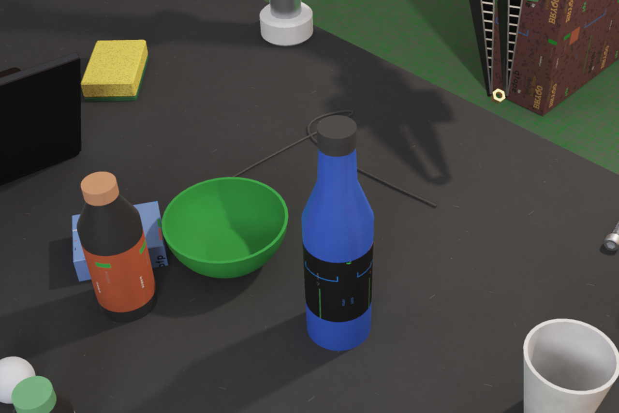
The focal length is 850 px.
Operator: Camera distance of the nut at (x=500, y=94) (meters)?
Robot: 0.894 m
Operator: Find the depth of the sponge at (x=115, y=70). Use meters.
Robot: 1.078 m
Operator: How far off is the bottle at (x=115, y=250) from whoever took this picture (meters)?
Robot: 0.742 m
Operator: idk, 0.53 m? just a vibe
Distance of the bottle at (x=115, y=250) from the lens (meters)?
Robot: 0.742 m
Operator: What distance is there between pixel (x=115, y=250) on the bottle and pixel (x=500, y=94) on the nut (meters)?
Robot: 0.43 m
